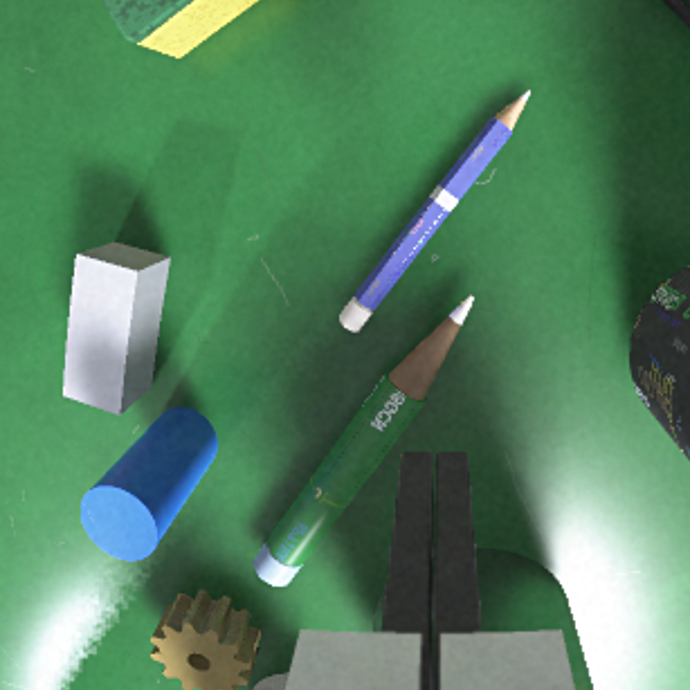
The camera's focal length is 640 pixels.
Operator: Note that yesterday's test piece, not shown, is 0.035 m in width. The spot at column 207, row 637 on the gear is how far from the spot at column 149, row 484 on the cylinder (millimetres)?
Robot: about 96 mm
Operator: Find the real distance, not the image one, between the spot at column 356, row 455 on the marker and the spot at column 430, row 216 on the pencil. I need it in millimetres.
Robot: about 85 mm
